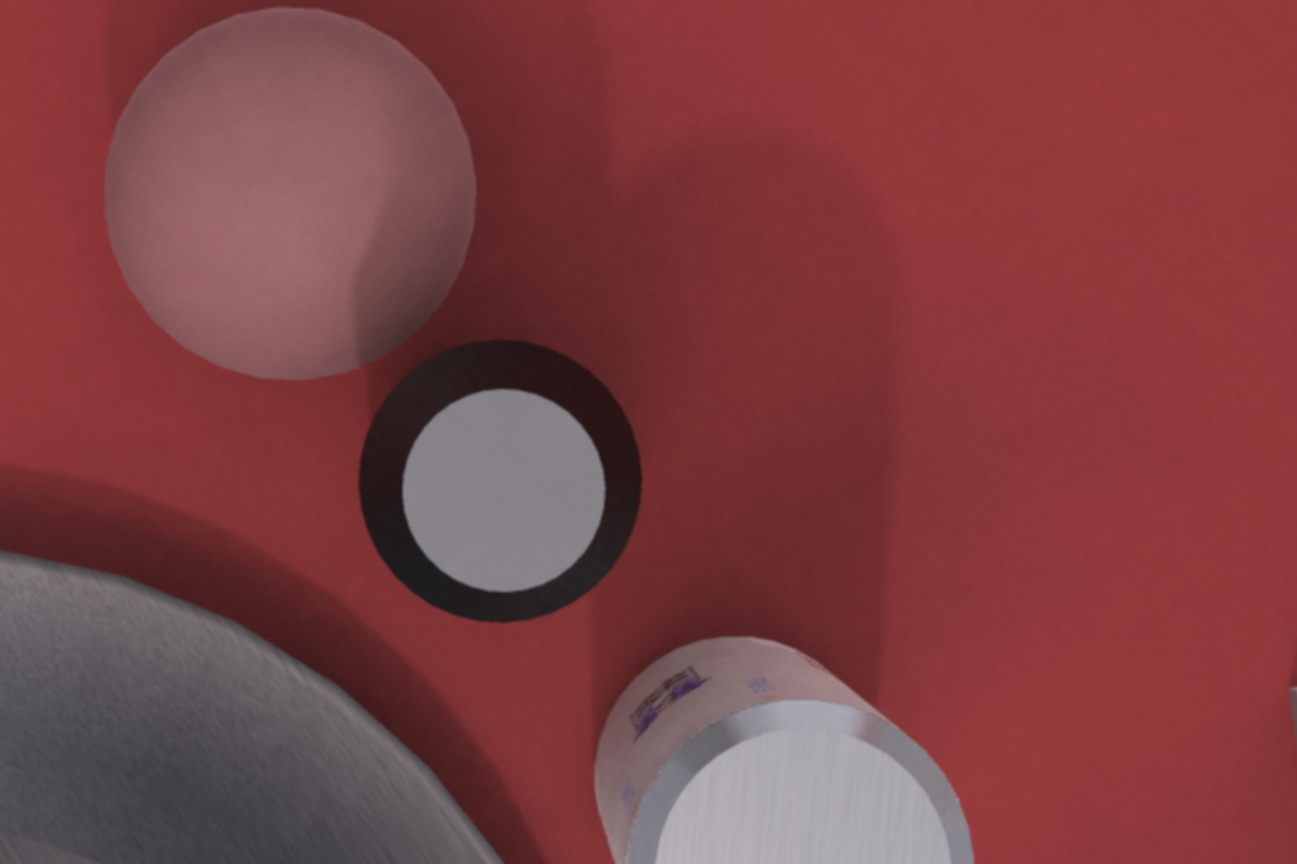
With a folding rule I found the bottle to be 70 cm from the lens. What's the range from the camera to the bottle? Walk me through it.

Depth ~ 70.0 cm (from the question)
So the depth is 70.0 cm.
